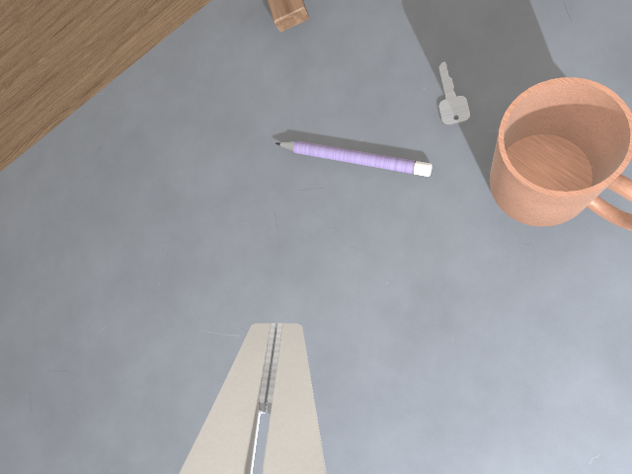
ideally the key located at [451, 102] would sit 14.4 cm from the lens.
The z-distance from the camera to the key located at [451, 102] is 38 cm.
